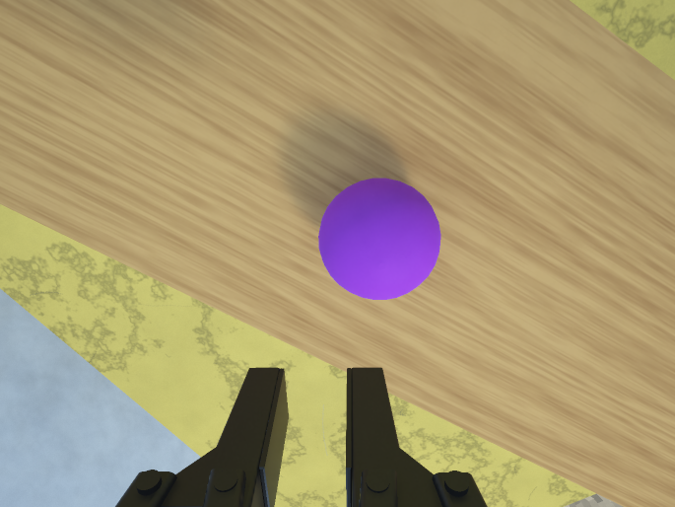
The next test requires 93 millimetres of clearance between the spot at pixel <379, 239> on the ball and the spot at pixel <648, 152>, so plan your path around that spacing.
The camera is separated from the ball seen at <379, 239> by 182 millimetres.
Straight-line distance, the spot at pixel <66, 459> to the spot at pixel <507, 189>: 596 millimetres.
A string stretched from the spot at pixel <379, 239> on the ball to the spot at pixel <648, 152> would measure 145 millimetres.
